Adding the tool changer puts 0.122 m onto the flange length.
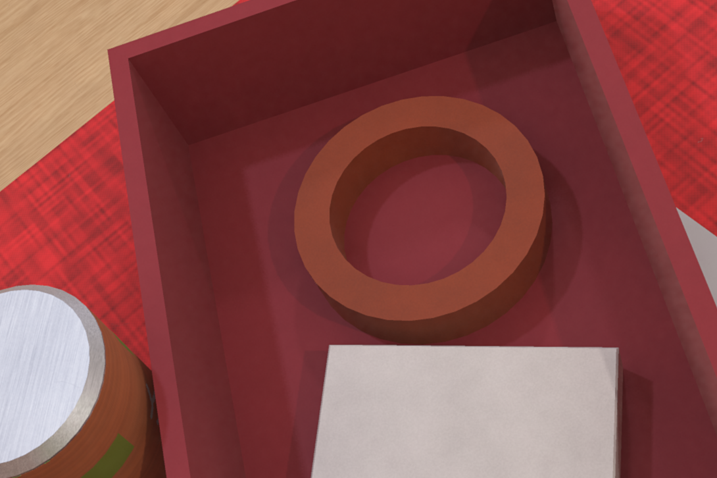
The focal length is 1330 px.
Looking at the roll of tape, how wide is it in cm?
10.5 cm.

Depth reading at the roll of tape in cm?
58.4 cm.

